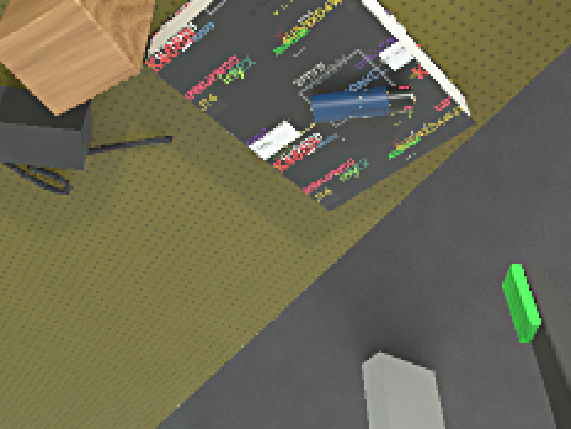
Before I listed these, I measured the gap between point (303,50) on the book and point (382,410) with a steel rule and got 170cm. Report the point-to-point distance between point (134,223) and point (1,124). ~14.4cm
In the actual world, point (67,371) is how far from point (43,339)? ~5.7cm
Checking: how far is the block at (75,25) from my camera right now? ~32cm
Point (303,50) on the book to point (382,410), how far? 170cm
